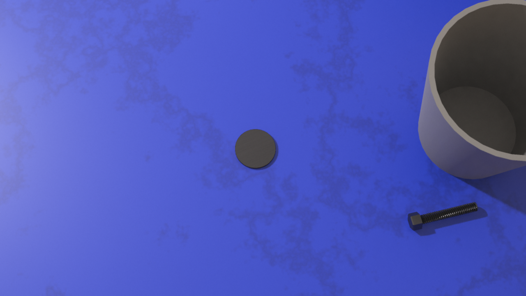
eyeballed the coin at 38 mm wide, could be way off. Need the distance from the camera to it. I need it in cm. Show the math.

Physical size: about 2.5 cm
Endpoints: (235, 149), (275, 149)
Size in pixels = 275 - 235 = 40 px
Focal length: about 680 px
Distance from the camera = focal length * physical size / size in pixels = 680 * 2.5 / 40 = 42.5 cm
